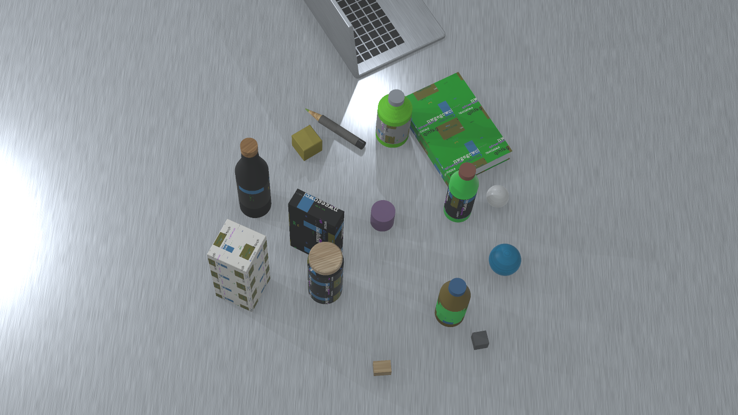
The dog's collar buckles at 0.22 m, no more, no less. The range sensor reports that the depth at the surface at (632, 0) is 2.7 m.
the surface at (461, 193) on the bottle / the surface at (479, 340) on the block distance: 0.3 m
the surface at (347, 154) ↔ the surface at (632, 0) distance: 0.79 m
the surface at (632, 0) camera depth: 2.7 m
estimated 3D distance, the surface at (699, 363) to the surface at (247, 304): 0.92 m
